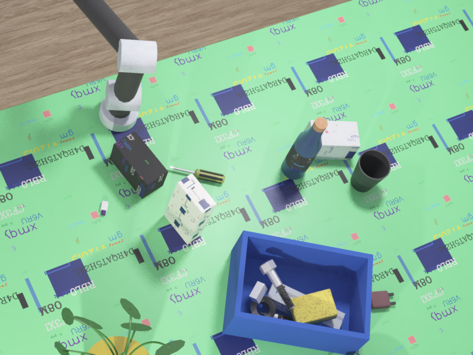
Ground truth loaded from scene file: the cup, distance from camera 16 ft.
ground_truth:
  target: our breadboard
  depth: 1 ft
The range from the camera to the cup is 16 ft.
